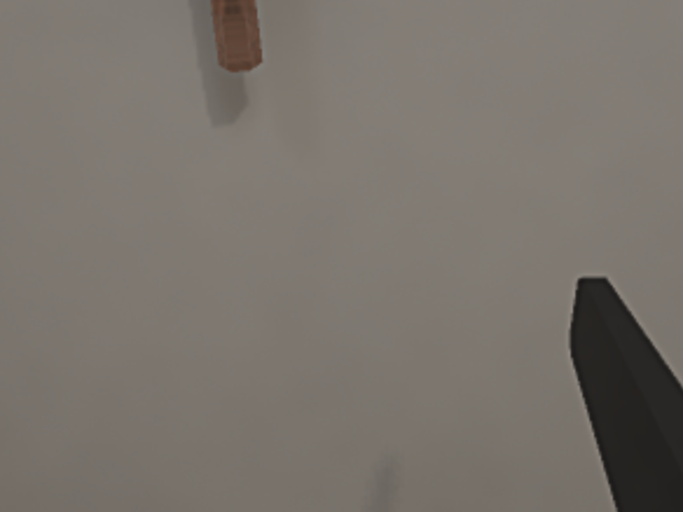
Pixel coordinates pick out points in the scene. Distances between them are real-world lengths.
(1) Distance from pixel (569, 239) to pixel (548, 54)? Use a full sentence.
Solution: From pixel (548, 54) to pixel (569, 239) it is 39 mm.
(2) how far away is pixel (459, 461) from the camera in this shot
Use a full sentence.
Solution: Along the camera's viewing axis, pixel (459, 461) is 224 mm out.
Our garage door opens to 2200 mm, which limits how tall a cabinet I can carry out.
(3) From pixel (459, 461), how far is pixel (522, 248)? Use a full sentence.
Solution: The direct distance between pixel (459, 461) and pixel (522, 248) works out to 55 mm.
